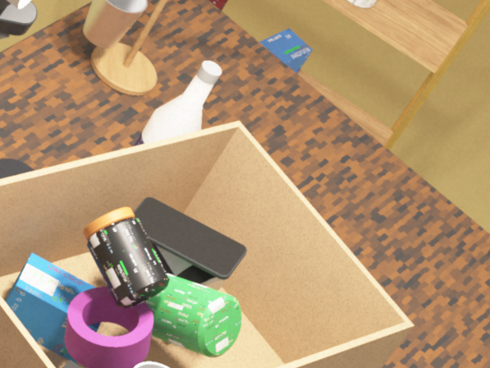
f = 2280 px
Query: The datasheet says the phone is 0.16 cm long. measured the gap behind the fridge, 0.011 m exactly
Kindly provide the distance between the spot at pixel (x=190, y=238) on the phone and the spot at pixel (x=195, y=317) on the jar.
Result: 0.16 m.
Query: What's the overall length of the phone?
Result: 0.16 cm can't be right. It looks like about 0.16 m.
